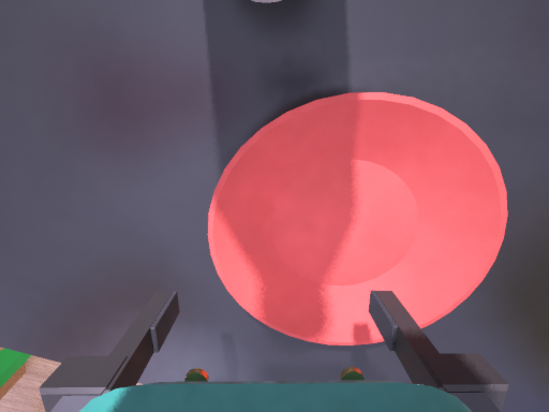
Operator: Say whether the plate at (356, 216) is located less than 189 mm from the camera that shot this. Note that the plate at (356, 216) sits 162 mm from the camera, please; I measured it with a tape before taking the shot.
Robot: yes
